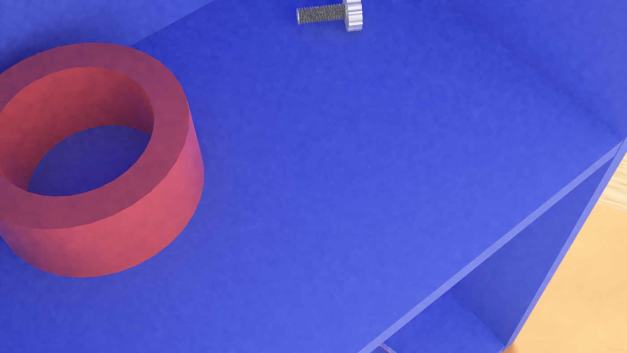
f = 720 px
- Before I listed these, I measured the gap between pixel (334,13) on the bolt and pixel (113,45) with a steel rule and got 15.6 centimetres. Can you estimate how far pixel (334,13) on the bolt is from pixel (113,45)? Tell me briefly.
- It's 15.6 centimetres, as stated.
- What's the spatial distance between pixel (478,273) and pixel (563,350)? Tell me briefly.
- 15.1 centimetres
